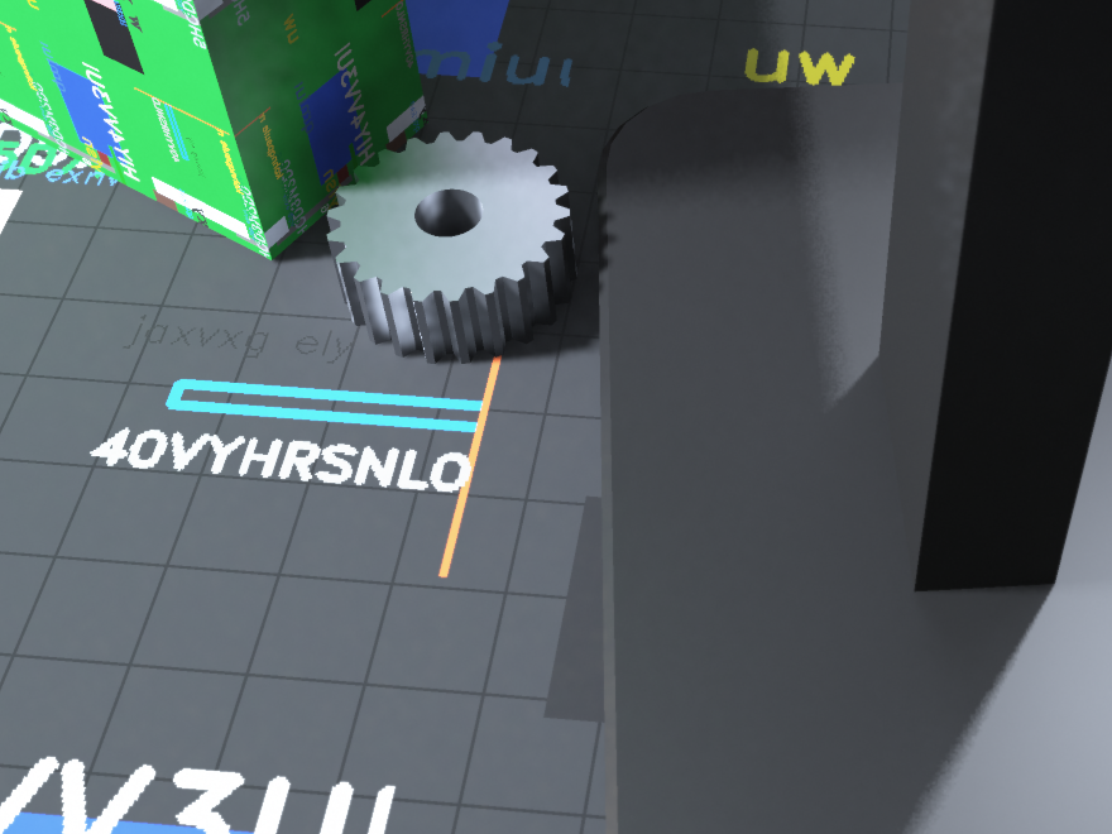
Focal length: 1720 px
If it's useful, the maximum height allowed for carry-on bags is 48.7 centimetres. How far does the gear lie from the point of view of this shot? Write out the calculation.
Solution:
Real size ≈ 4.8 cm
Edges: (336, 270), (572, 226)
Size in pixels = √((572 − 336)² + (270 − 226)²) = 240 px
Distance from the camera = focal length × real size / size in pixels = 1720 × 4.8 / 240 = 34.4 cm
